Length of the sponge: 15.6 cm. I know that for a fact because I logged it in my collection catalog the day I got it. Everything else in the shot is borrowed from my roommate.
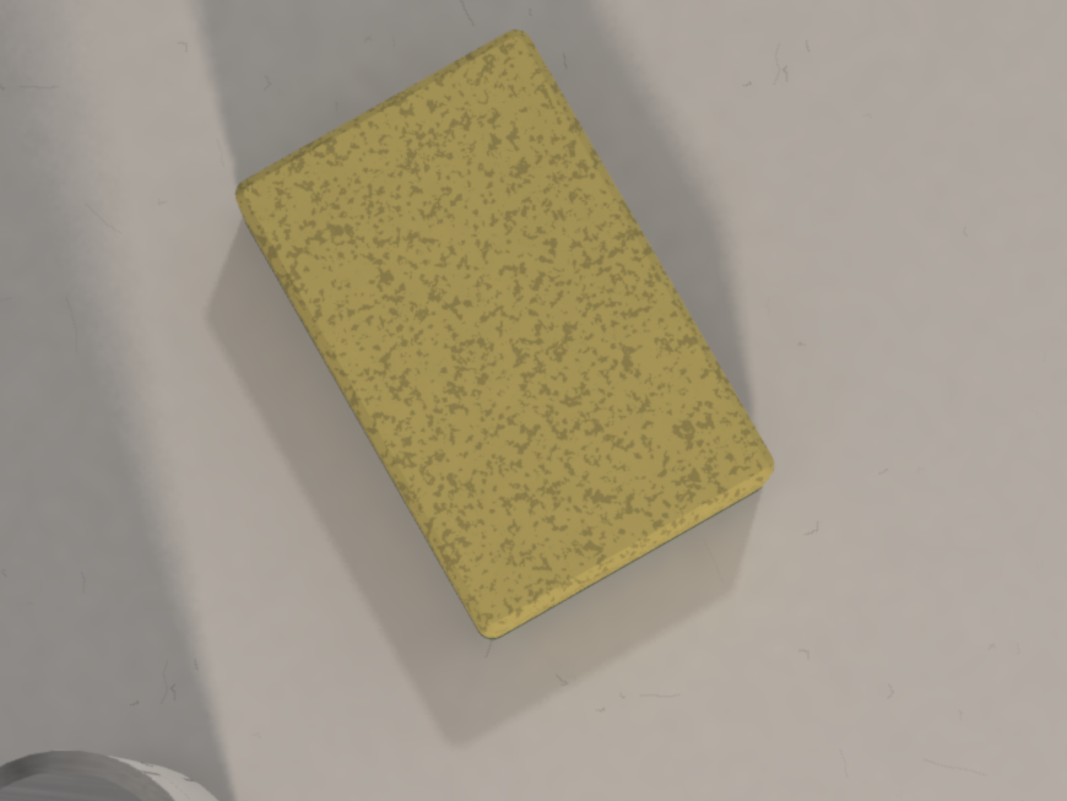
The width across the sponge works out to 10.1 cm.
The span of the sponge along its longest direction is 15.6 cm.
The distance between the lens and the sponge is 113.8 cm.
